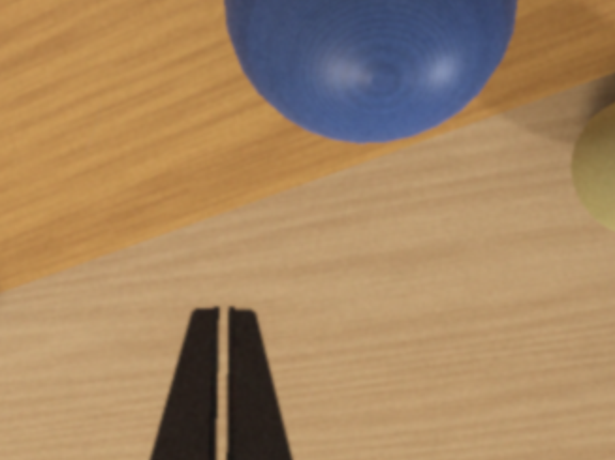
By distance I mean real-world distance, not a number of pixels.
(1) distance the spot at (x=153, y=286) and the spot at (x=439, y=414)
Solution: Estimated: 12.8 centimeters.
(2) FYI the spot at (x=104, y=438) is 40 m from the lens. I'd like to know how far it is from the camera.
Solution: It looks closer to 40 centimeters, so I'd double-check that 40 m.
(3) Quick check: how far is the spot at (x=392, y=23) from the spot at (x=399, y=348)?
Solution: 18.8 centimeters or so.
